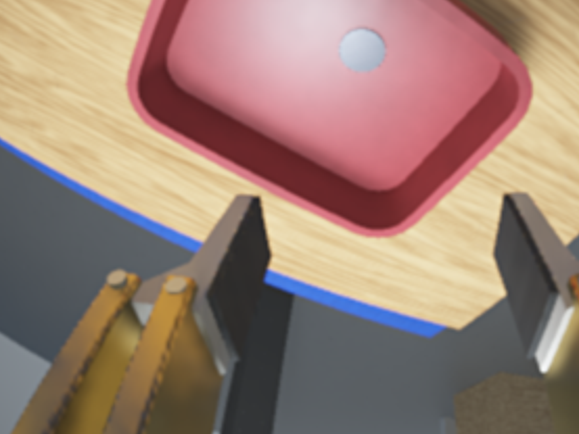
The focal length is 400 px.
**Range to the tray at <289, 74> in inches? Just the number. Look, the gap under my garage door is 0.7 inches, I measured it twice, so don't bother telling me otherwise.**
8.1

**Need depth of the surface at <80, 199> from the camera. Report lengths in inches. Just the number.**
61.1

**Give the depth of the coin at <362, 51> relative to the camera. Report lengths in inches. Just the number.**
7.3

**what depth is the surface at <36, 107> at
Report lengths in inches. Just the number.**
10.3

